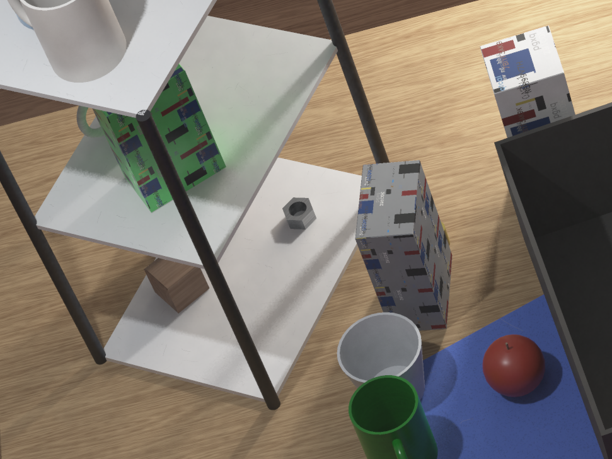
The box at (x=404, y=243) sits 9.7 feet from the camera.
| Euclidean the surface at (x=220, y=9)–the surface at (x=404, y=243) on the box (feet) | 5.8 |
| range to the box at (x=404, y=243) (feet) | 9.7 |
